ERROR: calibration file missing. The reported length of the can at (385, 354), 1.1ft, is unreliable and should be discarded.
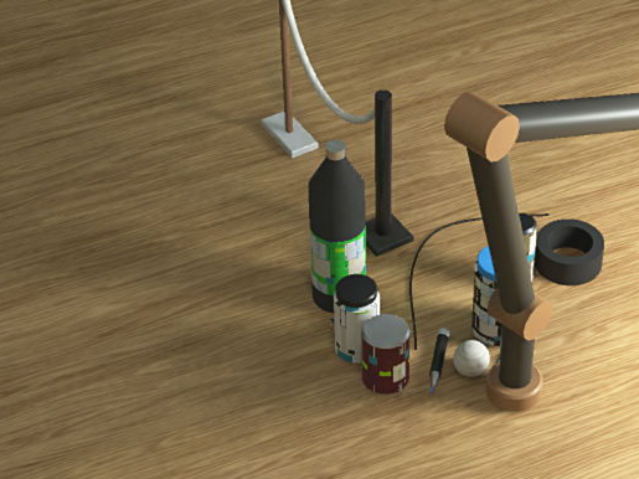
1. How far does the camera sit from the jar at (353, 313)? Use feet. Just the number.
9.1
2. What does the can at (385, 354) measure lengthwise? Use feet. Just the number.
0.4
